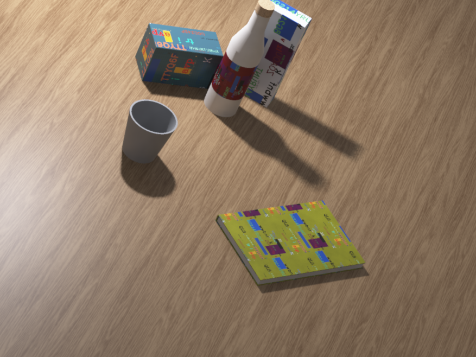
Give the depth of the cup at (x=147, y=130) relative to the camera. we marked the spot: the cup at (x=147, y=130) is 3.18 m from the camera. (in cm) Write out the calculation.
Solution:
Distance = 318.0 cm (given)
There's nothing to calculate: the depth is 318.0 cm.
